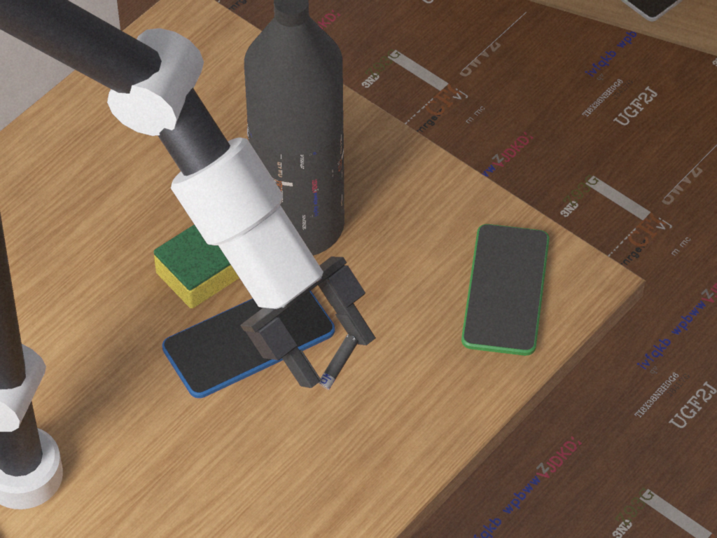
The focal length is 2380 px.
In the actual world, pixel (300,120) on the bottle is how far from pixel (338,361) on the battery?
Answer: 0.36 m.
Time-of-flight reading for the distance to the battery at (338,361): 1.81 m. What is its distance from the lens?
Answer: 1.81 m.
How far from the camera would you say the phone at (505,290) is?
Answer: 2.24 m.
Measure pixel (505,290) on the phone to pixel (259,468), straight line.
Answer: 0.3 m.
